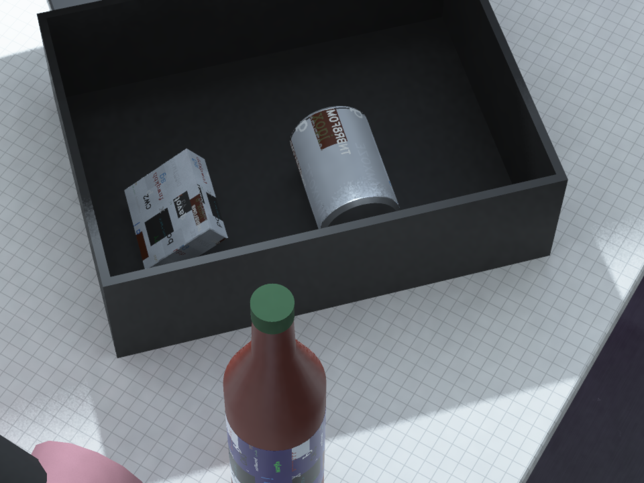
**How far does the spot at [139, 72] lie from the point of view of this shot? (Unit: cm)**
156 centimeters.

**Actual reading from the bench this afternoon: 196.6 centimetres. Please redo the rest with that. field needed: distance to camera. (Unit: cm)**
196.6 centimeters.

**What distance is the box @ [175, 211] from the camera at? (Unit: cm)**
180.5 centimeters.

